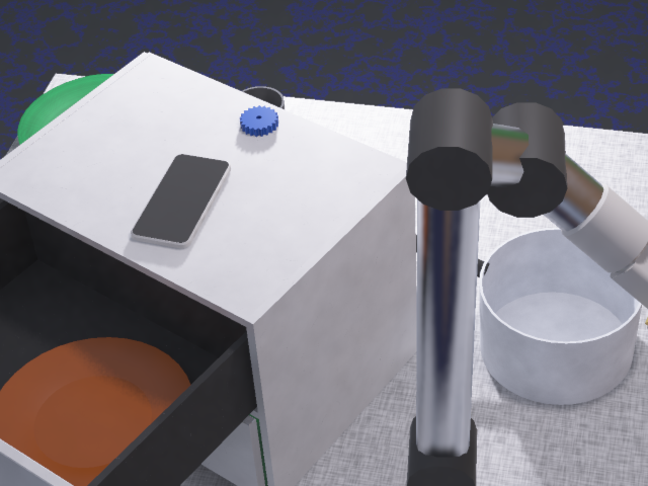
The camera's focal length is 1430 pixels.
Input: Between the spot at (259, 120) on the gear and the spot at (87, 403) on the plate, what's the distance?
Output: Roughly 39 centimeters.
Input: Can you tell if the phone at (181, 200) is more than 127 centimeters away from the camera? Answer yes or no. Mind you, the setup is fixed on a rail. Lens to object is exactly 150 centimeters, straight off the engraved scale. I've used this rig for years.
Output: yes
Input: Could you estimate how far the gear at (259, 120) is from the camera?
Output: It's 159 centimeters away.
